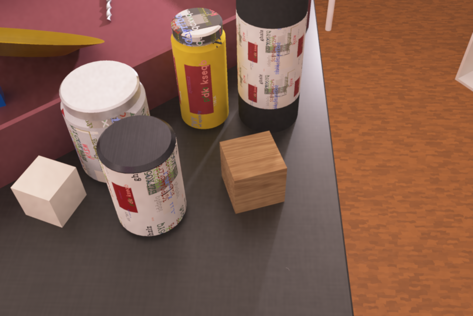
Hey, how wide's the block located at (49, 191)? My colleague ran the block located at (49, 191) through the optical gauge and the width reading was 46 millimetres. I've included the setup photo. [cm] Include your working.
True span ≈ 4.6 cm (your figure)
So the width is 4.6 cm.
